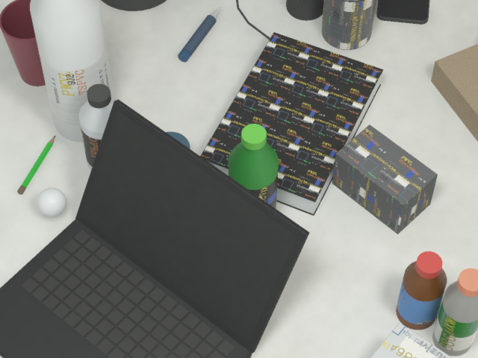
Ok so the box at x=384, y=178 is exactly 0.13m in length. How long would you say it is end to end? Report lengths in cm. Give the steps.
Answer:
Real size: about 13.0 cm (as stated)
There's nothing to calculate: the length is 13.0 cm.
